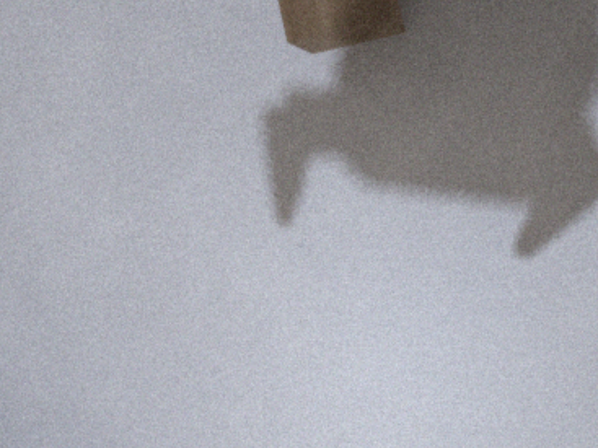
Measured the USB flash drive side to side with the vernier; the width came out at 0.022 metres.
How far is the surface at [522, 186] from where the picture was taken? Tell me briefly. The distance from the camera to the surface at [522, 186] is 0.202 metres.
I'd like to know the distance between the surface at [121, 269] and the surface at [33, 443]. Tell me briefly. As the crow flies, the surface at [121, 269] to the surface at [33, 443] is 0.127 metres.
